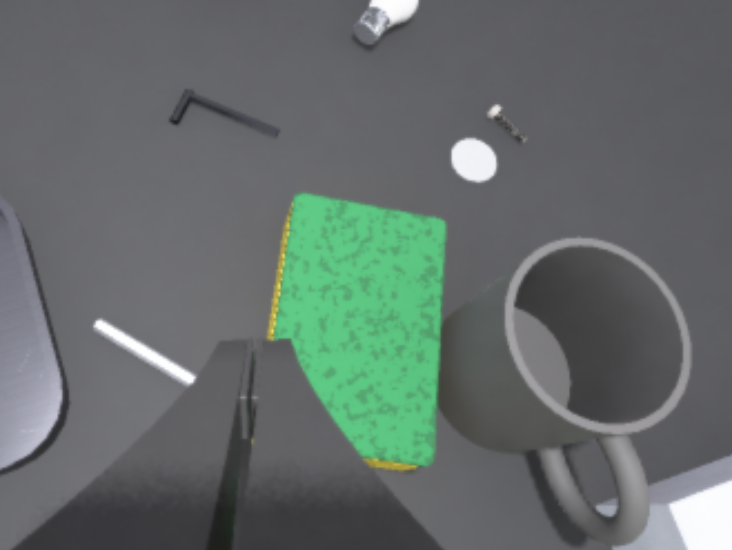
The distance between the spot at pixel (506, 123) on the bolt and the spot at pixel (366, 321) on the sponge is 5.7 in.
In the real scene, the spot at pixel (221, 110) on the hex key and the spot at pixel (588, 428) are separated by 8.1 in, point to point.
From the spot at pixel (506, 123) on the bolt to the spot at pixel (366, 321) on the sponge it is 5.7 in.
